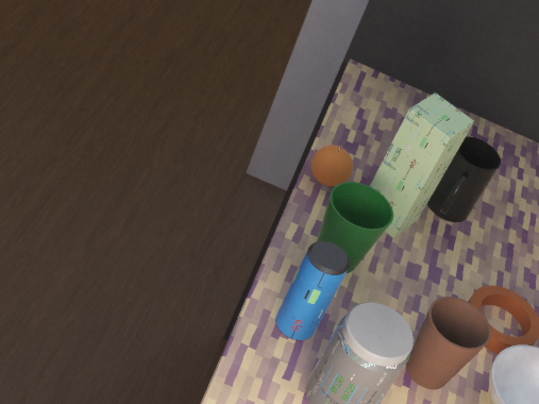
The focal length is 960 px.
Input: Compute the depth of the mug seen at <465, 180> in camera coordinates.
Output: Approx. 1397 mm
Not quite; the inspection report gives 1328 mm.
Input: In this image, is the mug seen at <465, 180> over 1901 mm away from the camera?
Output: No
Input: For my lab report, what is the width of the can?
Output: Approx. 50 mm
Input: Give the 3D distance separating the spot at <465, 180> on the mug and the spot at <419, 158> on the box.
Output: Approx. 109 mm
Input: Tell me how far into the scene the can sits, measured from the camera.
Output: Approx. 1080 mm
